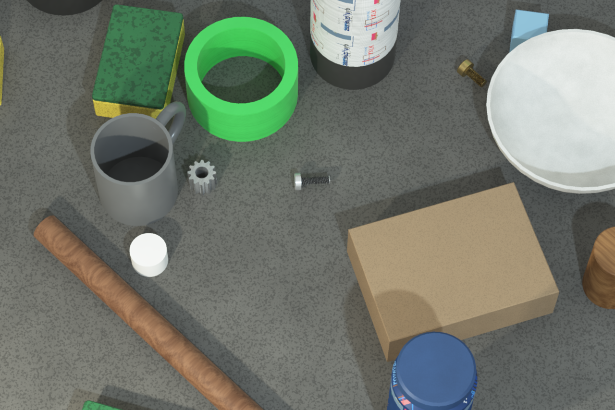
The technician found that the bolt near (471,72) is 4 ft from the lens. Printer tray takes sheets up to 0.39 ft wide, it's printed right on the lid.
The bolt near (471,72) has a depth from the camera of 4 ft.
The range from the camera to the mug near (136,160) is 4 ft.
